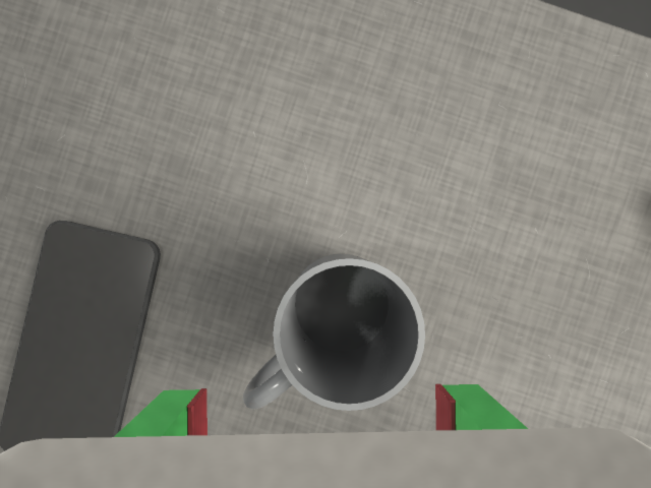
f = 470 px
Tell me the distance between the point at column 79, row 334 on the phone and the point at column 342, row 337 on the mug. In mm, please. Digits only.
176
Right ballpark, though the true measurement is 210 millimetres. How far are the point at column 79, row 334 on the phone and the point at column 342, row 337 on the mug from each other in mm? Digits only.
210
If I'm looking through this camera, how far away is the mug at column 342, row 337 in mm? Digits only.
380
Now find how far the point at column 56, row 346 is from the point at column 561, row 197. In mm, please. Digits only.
426
